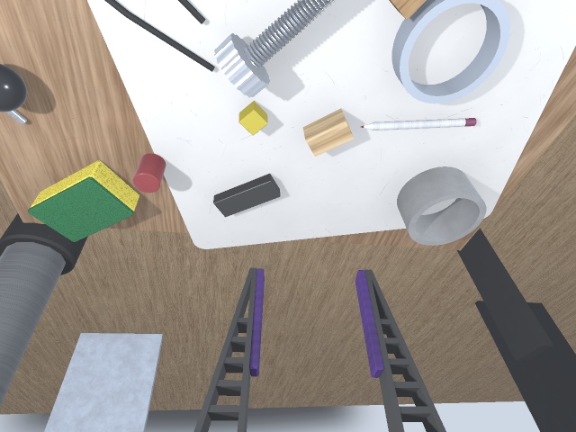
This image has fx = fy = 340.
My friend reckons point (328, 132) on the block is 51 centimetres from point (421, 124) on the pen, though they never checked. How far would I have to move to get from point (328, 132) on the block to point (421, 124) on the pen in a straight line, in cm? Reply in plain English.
About 10.4 centimetres apart.

